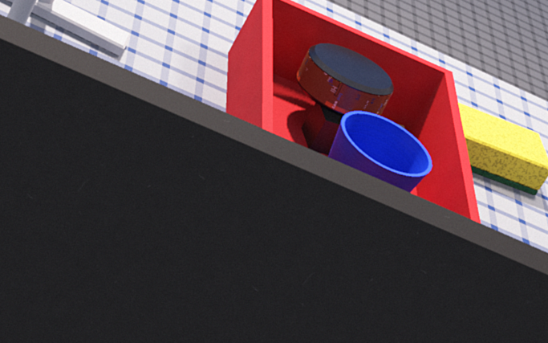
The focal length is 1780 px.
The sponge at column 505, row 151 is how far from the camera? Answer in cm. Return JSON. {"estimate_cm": 170.1}
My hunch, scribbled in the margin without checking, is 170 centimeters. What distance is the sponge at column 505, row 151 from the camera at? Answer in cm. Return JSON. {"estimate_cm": 170.1}
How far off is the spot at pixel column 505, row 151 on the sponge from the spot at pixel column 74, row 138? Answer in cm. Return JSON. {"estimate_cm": 96.9}
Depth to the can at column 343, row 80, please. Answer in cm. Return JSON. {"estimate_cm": 157.1}
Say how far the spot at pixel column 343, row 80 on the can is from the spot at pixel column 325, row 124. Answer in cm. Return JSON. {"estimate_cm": 4.2}
